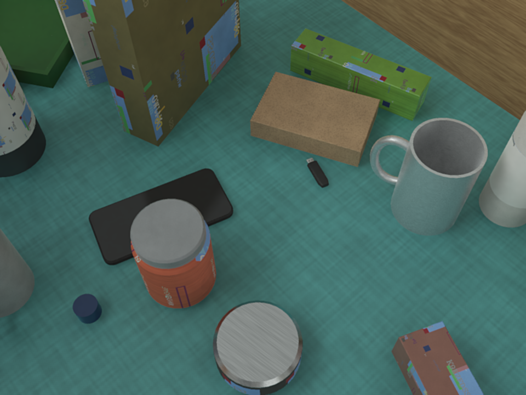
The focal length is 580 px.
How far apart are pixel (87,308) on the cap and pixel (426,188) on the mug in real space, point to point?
about 36 centimeters

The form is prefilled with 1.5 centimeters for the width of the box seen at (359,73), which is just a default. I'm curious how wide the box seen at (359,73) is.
about 5.3 centimeters

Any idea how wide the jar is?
about 7.1 centimeters

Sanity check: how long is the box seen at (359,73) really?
about 18.3 centimeters

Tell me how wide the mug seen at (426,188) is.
about 11.3 centimeters

